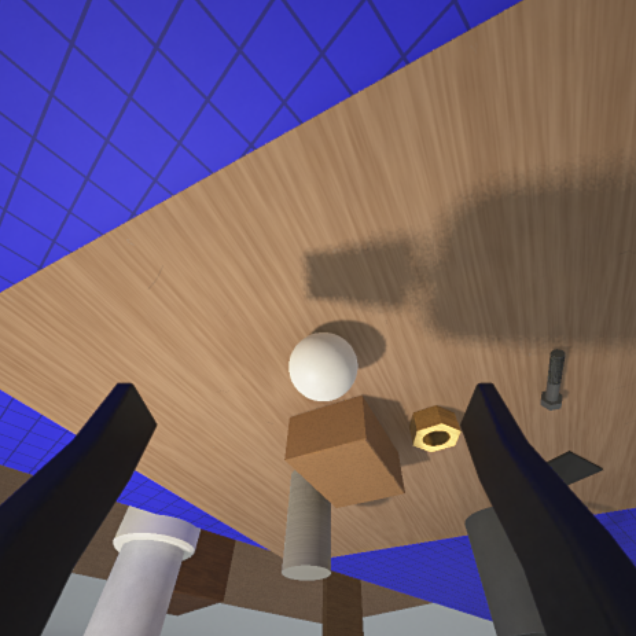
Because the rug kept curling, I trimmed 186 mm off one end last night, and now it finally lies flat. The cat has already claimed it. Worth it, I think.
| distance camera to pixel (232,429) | 262 mm. |
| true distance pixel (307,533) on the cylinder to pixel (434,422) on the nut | 134 mm. |
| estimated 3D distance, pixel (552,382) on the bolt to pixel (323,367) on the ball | 158 mm. |
